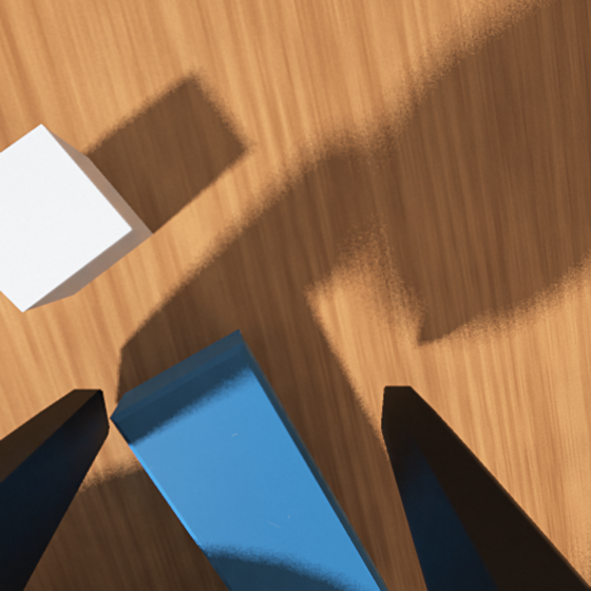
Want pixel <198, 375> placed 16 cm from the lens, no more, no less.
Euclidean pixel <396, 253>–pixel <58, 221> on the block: 8.8 cm
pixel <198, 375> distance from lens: 9.2 cm
